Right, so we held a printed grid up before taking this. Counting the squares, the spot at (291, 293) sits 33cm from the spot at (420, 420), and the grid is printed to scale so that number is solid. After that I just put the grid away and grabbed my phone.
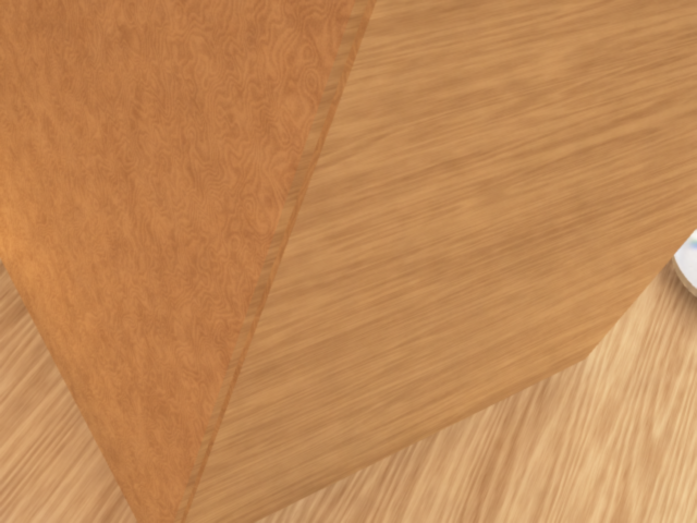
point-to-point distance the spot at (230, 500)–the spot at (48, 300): 20cm
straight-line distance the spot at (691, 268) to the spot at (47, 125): 65.9cm
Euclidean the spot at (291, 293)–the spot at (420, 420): 33cm
